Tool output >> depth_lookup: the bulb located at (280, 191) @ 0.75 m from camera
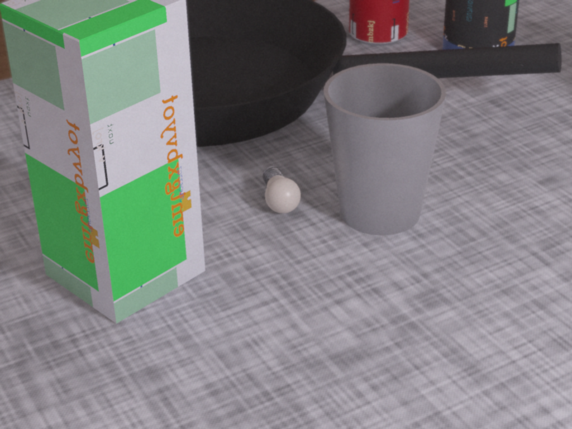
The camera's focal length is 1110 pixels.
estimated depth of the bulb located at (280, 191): 0.75 m
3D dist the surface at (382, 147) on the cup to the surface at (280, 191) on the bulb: 0.09 m
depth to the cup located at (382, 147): 0.69 m
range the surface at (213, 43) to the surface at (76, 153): 0.39 m
